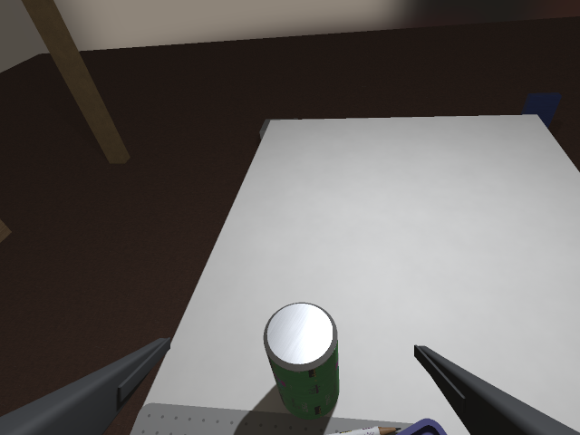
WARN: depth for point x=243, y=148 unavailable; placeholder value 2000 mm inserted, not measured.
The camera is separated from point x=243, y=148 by 2334 mm.
